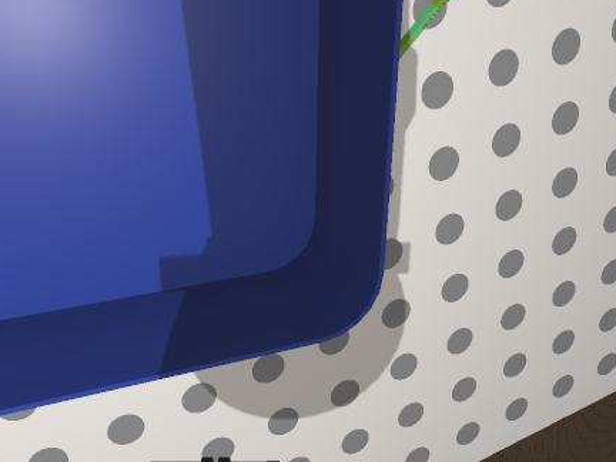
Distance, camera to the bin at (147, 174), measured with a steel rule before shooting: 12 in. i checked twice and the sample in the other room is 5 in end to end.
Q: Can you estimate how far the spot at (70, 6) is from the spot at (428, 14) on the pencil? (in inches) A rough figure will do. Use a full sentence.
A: Going straight from the spot at (428, 14) on the pencil to the spot at (70, 6) covers 7 in.
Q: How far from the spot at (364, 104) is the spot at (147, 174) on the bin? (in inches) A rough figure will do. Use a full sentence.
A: Taking depth into account, the spot at (147, 174) on the bin and the spot at (364, 104) are 4 in apart.
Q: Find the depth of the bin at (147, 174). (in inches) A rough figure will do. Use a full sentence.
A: The distance from the camera to the bin at (147, 174) is 12 in.
